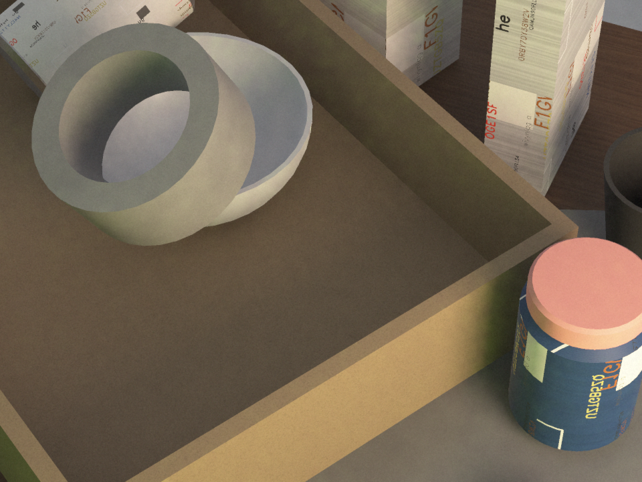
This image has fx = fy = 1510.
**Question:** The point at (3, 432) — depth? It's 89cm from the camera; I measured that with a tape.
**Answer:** 89cm

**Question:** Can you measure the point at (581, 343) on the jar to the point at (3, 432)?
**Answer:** 34.4cm

